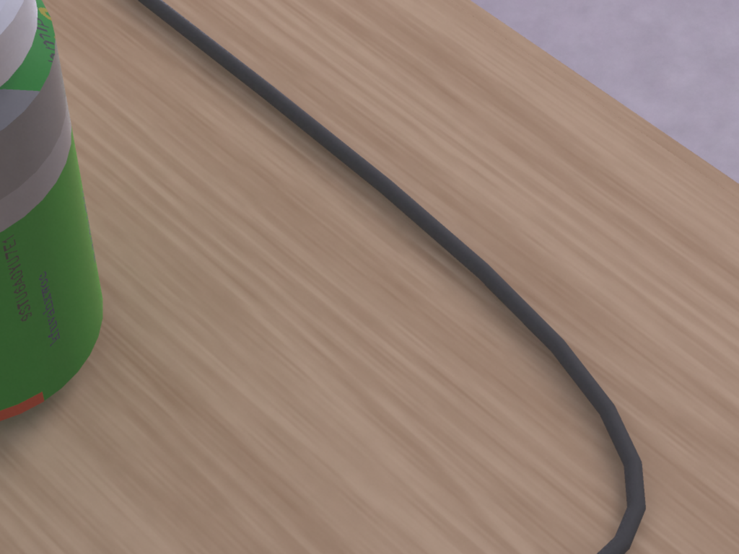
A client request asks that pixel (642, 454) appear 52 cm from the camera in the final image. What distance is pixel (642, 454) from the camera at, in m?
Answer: 0.422 meters
